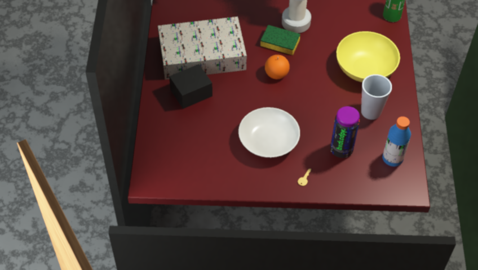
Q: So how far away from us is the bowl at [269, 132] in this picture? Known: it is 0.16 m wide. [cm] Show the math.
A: Real size = 16.0 cm (your figure)
Edge pixels: (238, 132), (299, 132)
Apparent size = 299 − 238 = 61 px
Focal length ≈ 850 px
Depth = focal length × real size ÷ apparent size = 850 × 16.0 ÷ 61 = 223.0 cm
